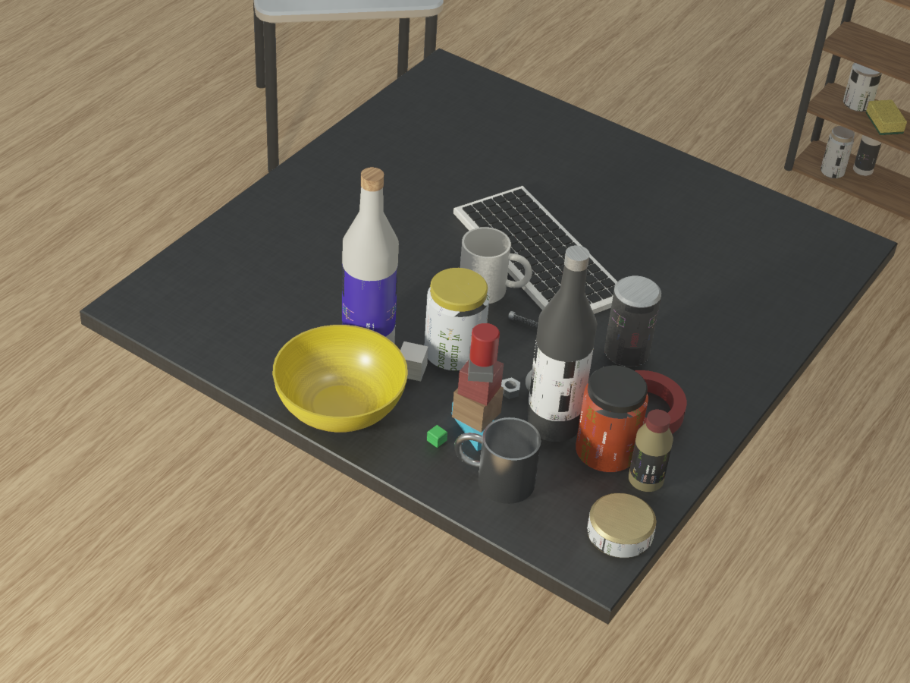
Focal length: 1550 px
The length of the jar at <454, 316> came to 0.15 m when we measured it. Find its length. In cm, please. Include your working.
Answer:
True size ≈ 15.0 cm (your figure)
So the length is 15.0 cm.
